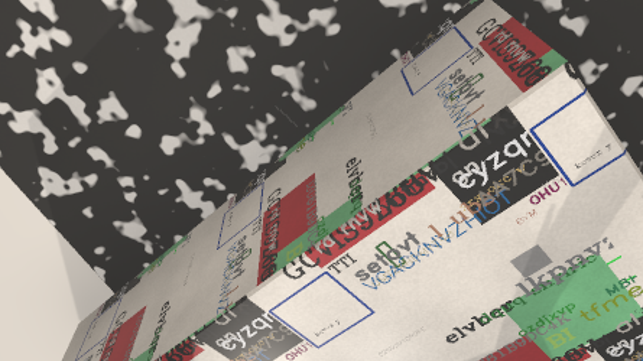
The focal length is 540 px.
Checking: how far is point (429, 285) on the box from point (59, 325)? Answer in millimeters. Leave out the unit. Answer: 169
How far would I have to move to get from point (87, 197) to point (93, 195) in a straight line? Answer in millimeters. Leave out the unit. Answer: 2
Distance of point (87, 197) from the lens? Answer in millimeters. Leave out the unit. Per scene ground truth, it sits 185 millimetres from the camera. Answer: 185
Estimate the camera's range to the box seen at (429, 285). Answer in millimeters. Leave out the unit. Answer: 131
